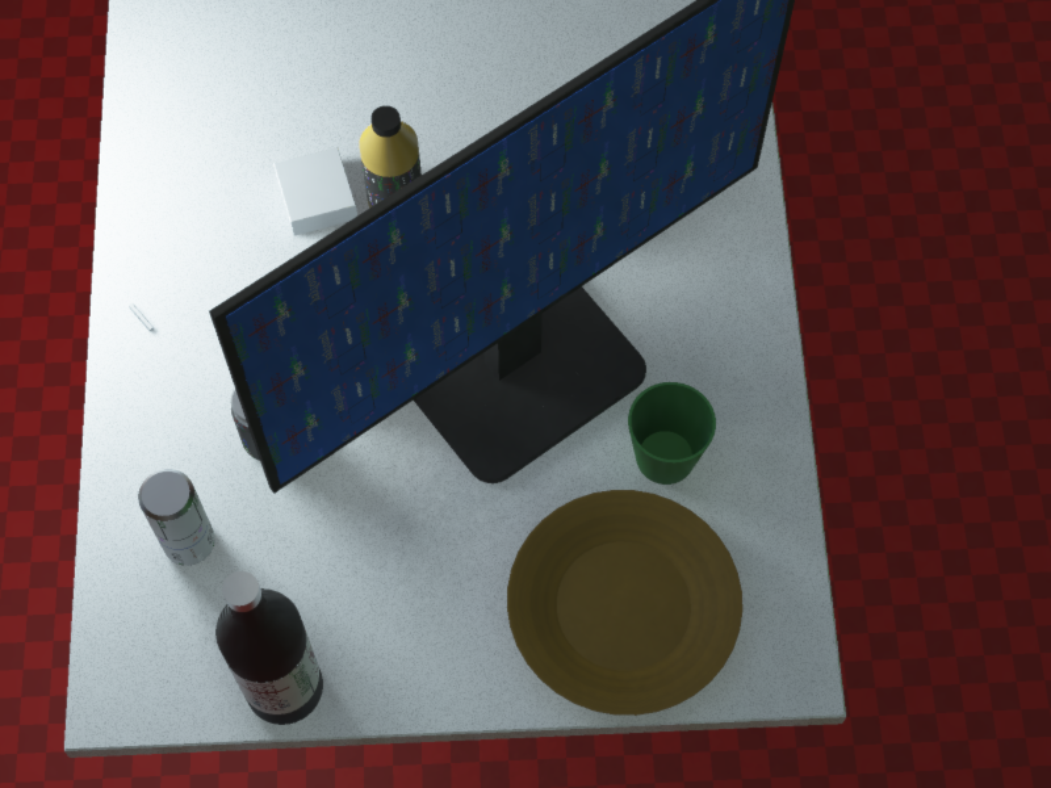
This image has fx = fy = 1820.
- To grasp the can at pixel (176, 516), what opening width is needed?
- 0.05 meters.
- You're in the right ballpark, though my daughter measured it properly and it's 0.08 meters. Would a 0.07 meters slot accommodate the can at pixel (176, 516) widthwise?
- No.
